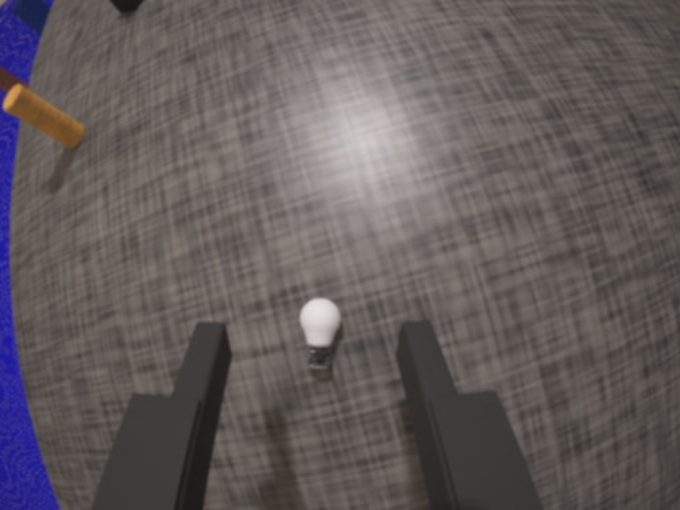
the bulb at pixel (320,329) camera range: 17.3 centimetres.
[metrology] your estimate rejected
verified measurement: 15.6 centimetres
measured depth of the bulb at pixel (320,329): 15.6 centimetres.
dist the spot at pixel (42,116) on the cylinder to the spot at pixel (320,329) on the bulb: 23.9 centimetres.
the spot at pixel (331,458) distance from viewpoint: 16.1 centimetres.
